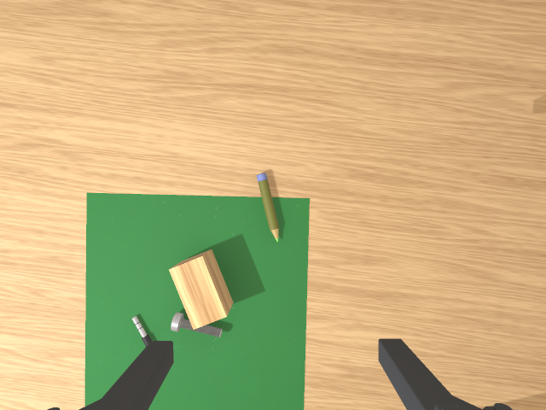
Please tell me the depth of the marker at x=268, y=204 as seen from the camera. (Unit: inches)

approx. 16.4 inches

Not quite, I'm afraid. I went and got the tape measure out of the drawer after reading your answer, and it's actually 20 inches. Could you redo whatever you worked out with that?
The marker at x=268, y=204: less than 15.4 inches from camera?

no

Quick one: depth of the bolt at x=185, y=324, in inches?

approx. 20.2 inches

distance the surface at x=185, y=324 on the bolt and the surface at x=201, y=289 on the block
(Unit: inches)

approx. 3.5 inches

